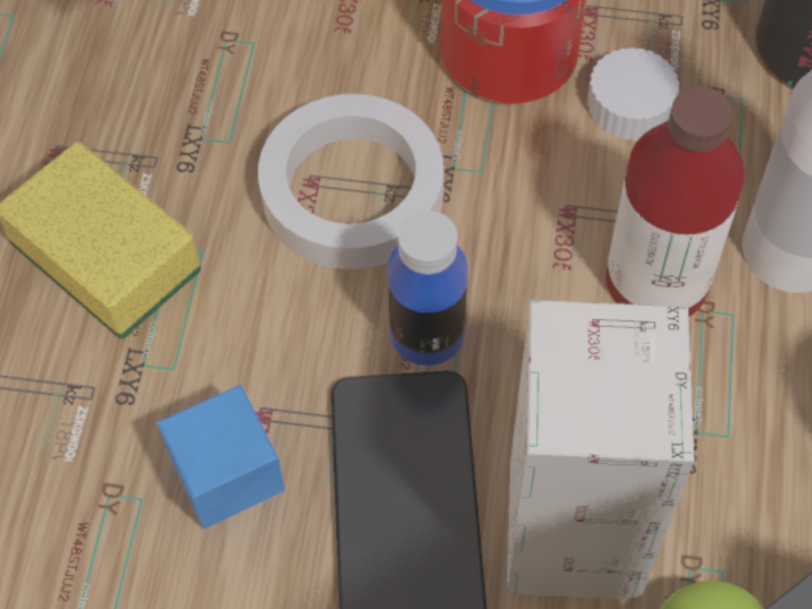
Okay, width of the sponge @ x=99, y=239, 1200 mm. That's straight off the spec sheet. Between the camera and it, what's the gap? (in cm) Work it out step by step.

1200 mm can't be right, so I'll go by the picture.
Actual size: about 6.9 cm
Edge pixels: (58, 284), (139, 191)
Size in pixels = sqrt((139 - 58)^2 + (284 - 191)^2) = 123 px
Focal length: about 1530 px
Distance = focal length * actual size / size in pixels = 1530 * 6.9 / 123 = 85.8 cm
